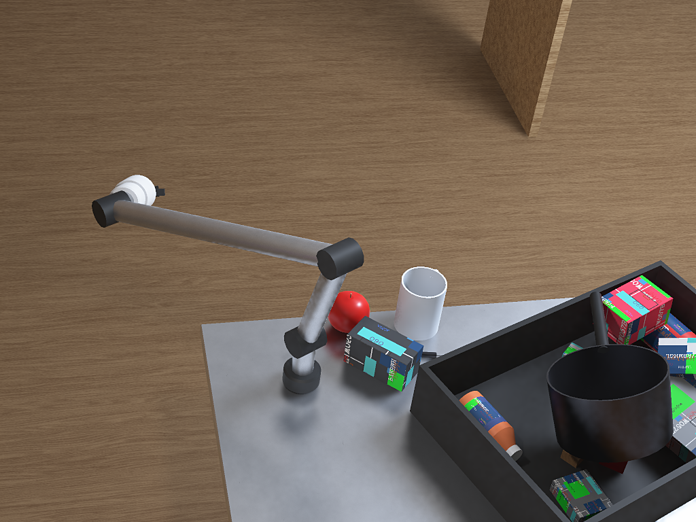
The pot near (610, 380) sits 6.5 feet from the camera.
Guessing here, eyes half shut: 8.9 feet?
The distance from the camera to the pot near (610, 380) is 6.5 feet.
